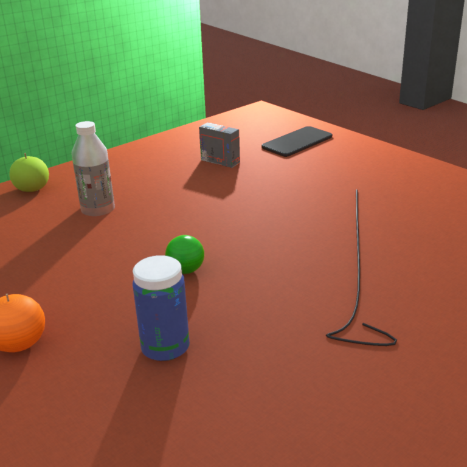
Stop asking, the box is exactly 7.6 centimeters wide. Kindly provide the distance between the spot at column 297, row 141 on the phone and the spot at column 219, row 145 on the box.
17.8 centimeters
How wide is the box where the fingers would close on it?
7.6 centimeters
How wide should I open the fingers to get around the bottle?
5.3 centimeters
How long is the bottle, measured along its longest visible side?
15 centimeters
